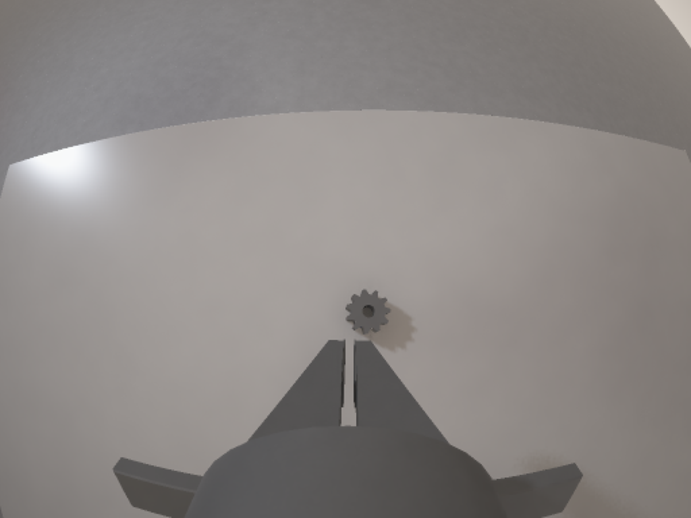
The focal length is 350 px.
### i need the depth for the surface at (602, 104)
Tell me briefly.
Looks like 1581 millimeters.

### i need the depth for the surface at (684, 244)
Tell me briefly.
I'd say 296 millimeters.

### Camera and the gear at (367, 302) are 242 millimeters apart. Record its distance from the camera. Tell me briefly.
No need to estimate: it's 242 millimeters.

